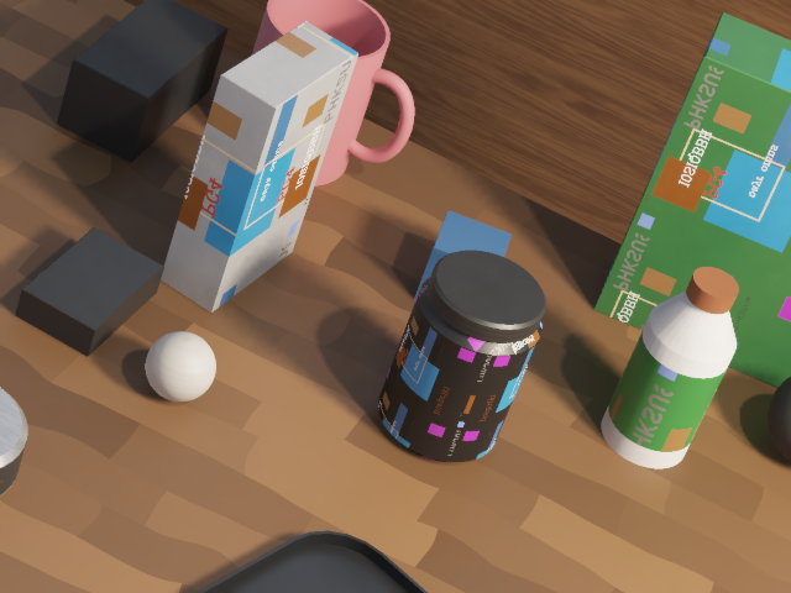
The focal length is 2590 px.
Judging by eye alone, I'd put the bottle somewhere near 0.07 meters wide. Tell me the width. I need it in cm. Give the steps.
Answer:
Depth ≈ 162.7 cm
Opposite edges: (636, 347), (717, 385)
Apparent size = √((717 - 636)² + (385 - 347)²) = 89 px
True size = depth · apparent size / focal length = 162.7 · 89 / 2590 = 5.6 cm
